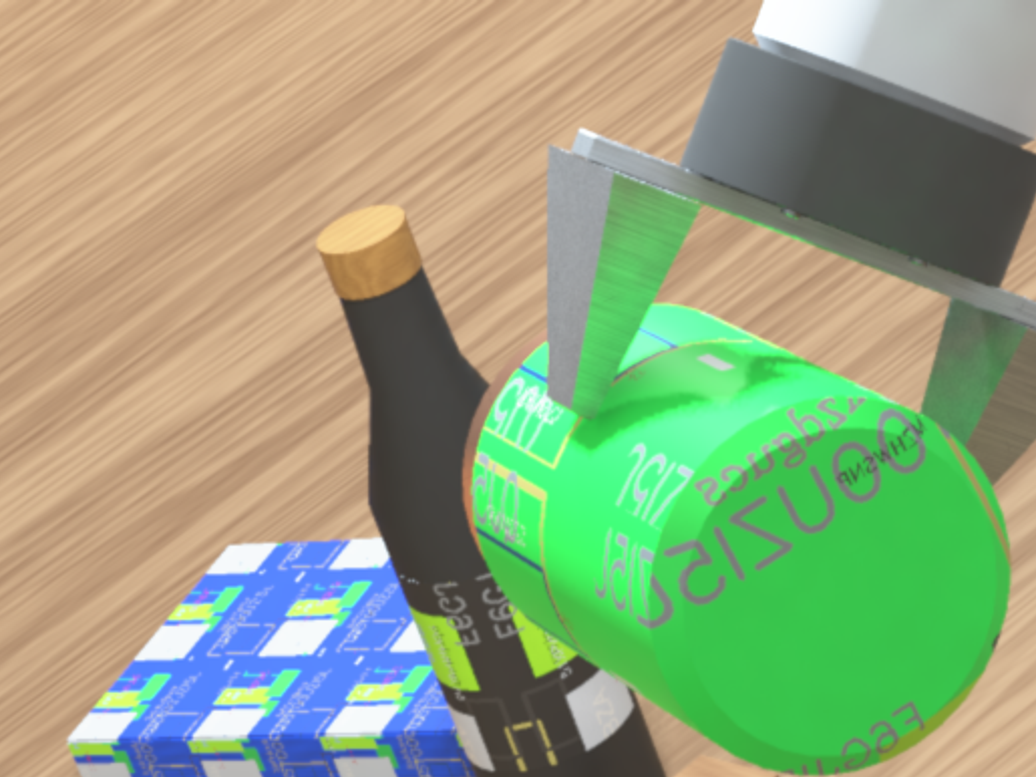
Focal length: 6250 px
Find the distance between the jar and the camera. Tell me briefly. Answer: Depth: 1.38 m.
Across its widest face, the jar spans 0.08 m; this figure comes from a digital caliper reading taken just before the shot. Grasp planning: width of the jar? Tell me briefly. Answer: 0.08 m wide.
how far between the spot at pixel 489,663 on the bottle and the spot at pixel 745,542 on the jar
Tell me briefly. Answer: Straight line: 0.64 m.
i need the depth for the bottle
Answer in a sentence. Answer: That's 1.95 m.
